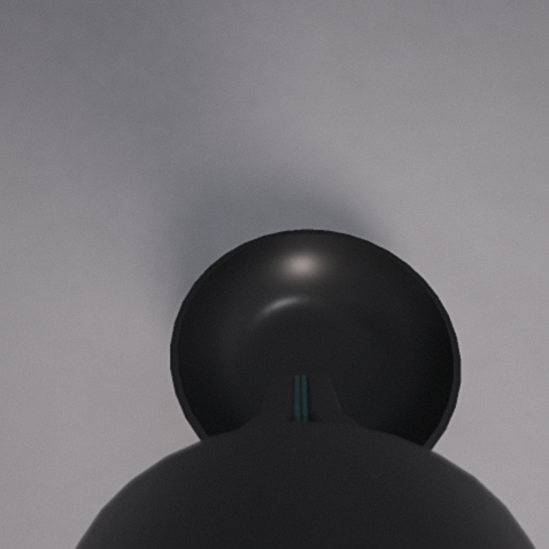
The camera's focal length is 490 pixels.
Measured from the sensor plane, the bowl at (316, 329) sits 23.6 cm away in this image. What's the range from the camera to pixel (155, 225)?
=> ~27.5 cm
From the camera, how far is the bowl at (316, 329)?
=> 23.6 cm
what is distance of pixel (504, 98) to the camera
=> ~34.8 cm
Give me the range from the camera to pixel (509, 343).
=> ~23.8 cm
